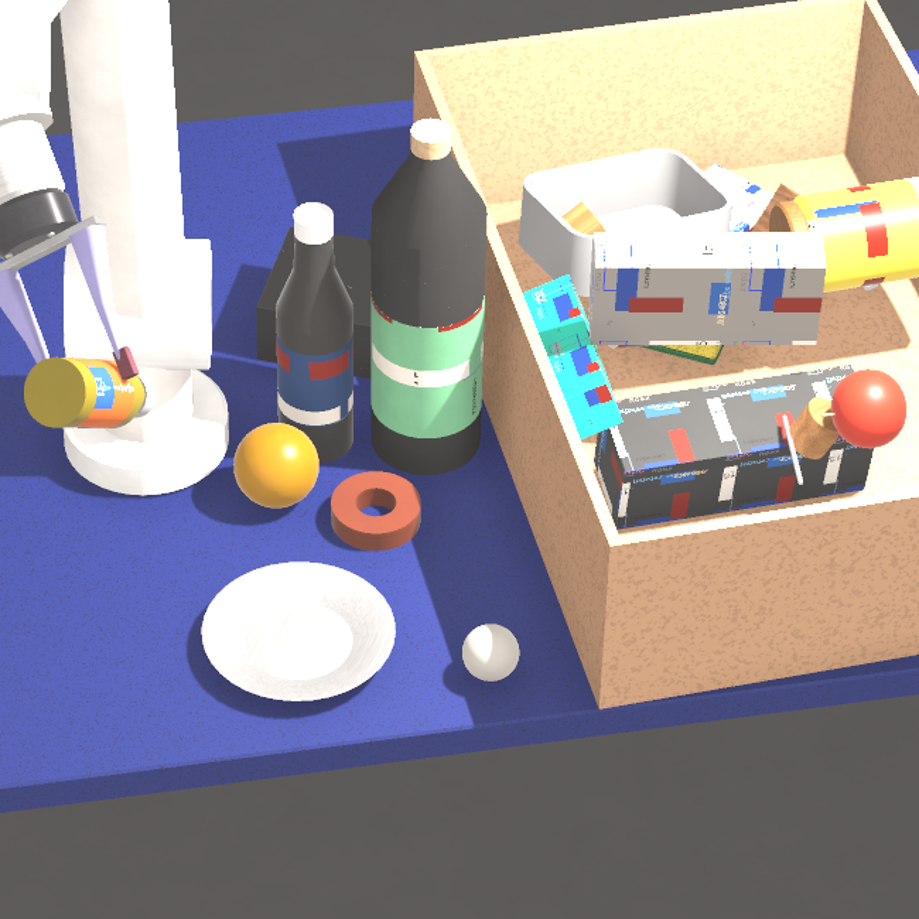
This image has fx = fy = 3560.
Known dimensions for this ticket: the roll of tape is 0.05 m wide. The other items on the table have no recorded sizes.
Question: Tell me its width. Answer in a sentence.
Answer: The roll of tape measures 0.05 m across.

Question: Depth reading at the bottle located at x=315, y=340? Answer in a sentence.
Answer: The distance from the camera to the bottle located at x=315, y=340 is 1.98 m.

